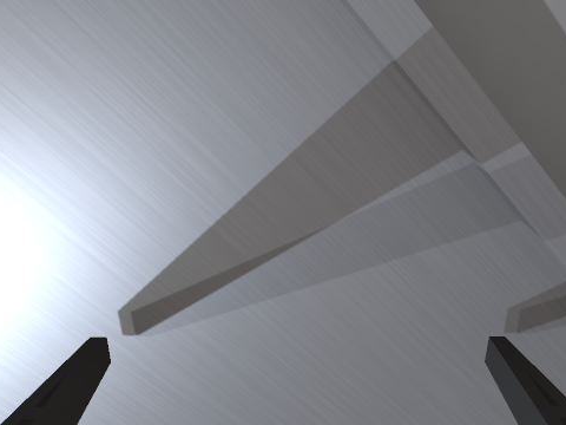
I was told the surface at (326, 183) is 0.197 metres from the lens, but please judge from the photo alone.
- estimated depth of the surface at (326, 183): 0.097 metres
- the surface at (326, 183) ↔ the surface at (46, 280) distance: 0.066 metres
